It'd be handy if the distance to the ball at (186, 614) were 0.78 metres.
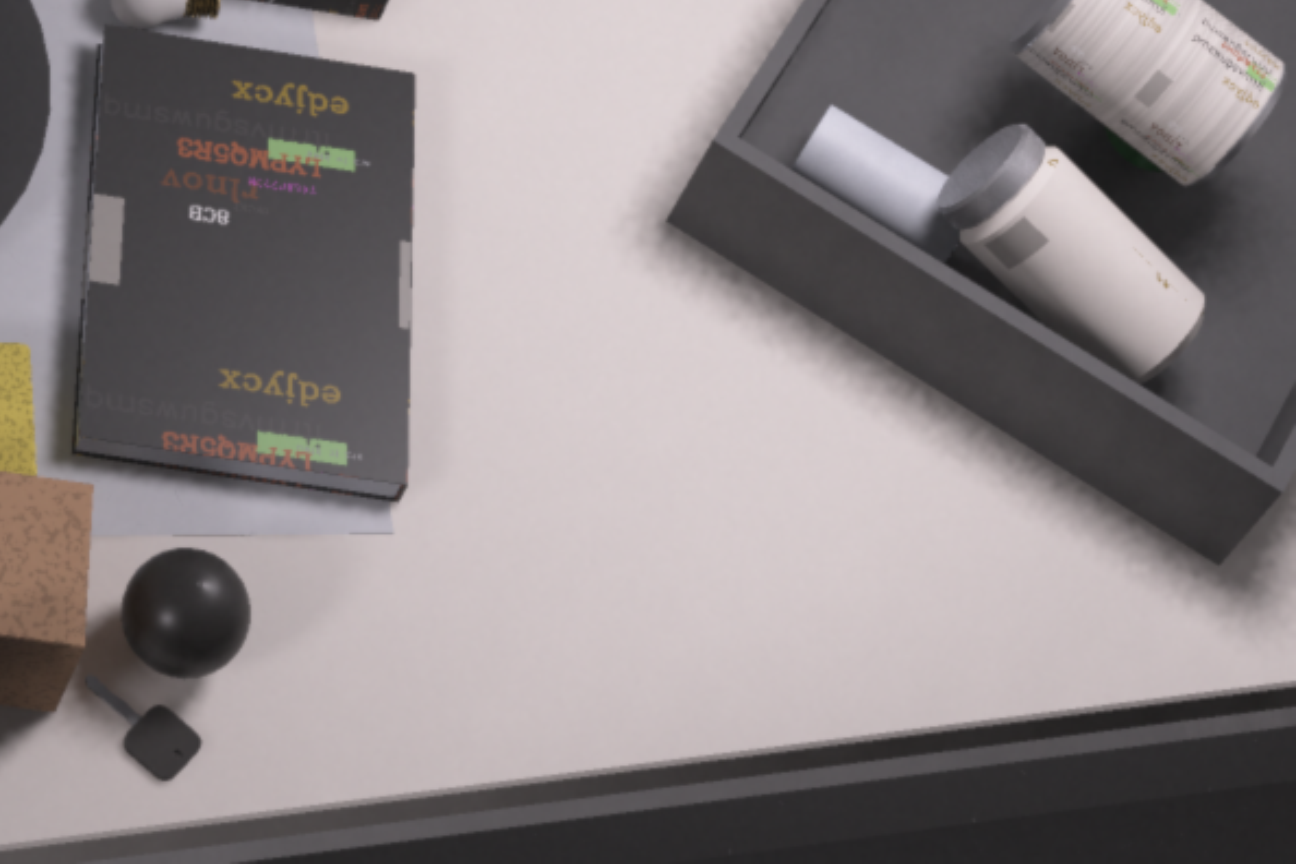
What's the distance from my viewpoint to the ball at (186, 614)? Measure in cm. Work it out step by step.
Physical span ≈ 5.6 cm
Endpoints: (121, 613), (249, 613)
Apparent span = 249 - 121 = 128 px
Focal length ≈ 4840 px
Depth = focal length * physical span / apparent span = 4840 * 5.6 / 128 = 211.8 cm
